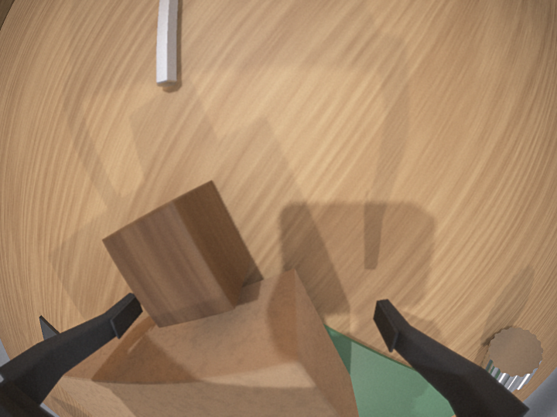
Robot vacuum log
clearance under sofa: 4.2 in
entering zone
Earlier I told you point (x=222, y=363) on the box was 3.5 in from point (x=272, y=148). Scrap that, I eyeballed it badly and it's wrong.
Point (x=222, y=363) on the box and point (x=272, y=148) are 3 in apart.
